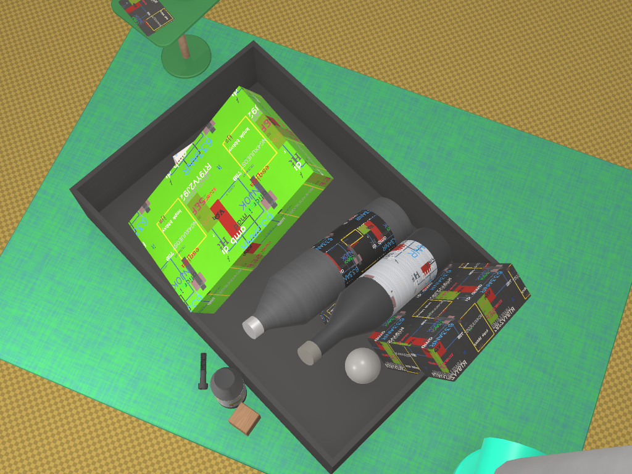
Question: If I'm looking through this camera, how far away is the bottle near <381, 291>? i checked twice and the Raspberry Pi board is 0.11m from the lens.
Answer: 1.24m

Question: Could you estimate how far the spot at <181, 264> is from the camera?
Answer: 1.31m

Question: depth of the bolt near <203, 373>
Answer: 1.37m

